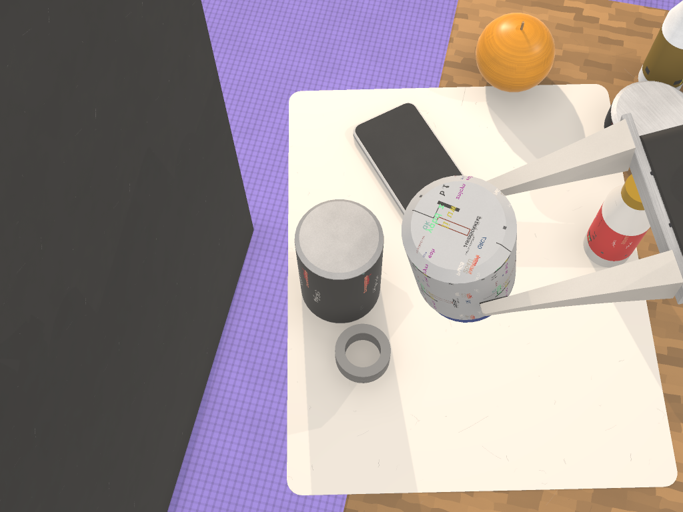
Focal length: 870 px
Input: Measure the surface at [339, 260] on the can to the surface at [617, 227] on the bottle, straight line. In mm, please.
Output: About 247 mm.
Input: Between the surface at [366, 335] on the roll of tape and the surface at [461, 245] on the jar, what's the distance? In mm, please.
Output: 315 mm
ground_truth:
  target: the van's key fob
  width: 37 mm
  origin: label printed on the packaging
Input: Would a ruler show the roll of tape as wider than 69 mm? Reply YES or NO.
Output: NO
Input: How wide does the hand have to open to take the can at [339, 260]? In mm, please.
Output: My estimate is 69 mm.
